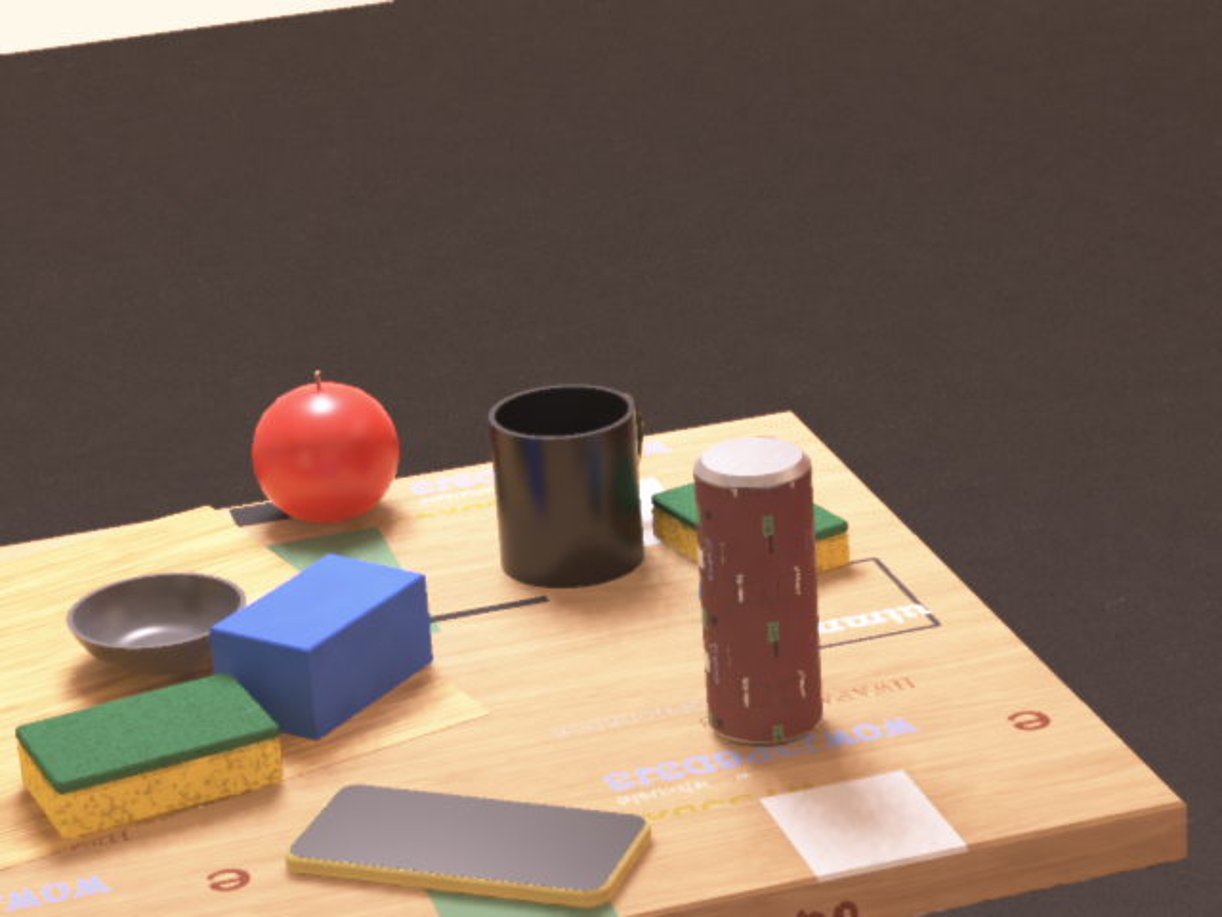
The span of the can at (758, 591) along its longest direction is 14 cm.
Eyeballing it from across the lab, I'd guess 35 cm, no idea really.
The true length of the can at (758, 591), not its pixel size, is 14 cm.
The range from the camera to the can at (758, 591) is 151 cm.
